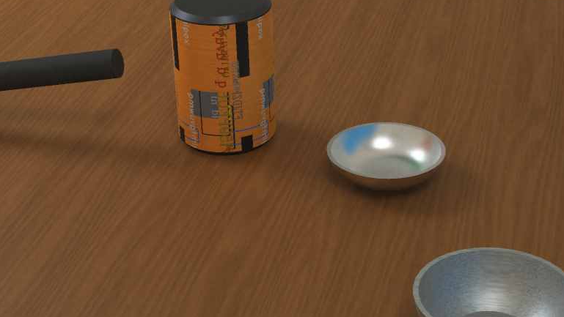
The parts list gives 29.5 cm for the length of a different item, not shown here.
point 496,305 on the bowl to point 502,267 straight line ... 2.2 cm
